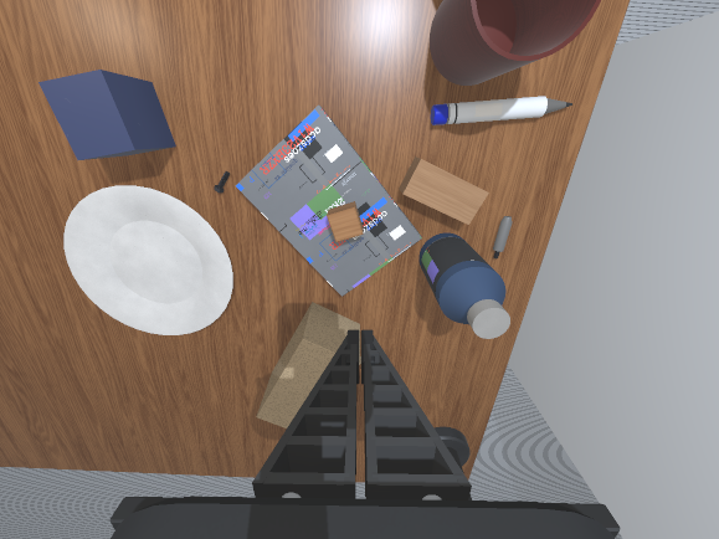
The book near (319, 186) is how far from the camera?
0.31 m.
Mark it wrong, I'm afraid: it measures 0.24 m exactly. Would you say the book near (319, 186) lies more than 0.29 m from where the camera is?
No.
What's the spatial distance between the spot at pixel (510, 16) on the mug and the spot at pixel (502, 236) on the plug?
0.16 m.
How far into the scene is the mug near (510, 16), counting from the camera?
0.21 m.
